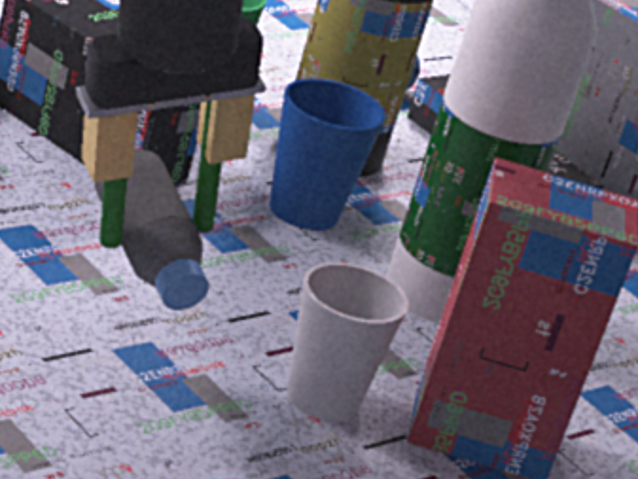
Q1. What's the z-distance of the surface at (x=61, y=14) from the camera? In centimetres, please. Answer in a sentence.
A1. The depth is 155 cm.

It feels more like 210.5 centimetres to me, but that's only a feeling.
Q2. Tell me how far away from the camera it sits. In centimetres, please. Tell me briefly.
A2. About 155 cm.

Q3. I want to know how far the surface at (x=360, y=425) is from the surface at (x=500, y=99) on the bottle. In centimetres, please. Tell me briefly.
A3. Somewhere around 24.4 cm.

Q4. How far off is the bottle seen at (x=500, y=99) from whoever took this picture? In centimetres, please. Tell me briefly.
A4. Approximately 140.6 cm.

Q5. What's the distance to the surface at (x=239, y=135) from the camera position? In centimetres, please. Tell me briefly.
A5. 122.5 cm.

